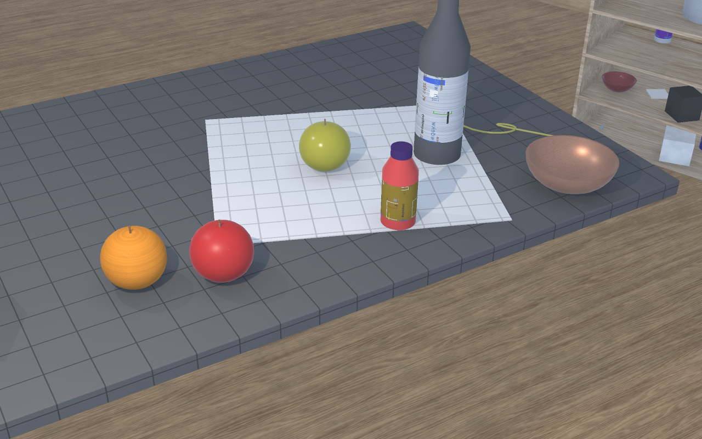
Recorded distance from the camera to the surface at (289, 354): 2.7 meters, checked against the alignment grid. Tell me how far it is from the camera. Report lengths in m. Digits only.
2.7
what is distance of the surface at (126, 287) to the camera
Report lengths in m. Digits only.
1.47
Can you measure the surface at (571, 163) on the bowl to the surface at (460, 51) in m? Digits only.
0.33
